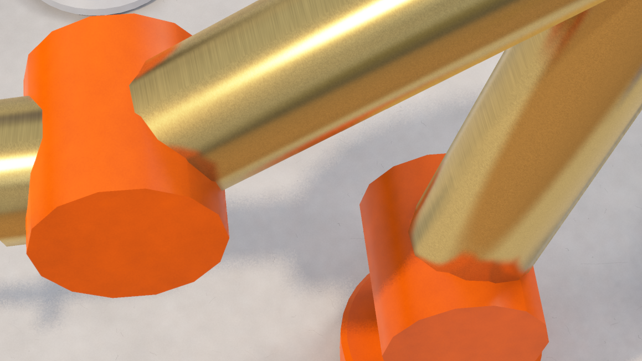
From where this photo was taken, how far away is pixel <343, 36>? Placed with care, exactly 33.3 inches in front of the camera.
33.3 inches
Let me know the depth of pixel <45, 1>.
Approx. 54.5 inches
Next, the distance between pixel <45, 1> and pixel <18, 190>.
Approx. 20 inches
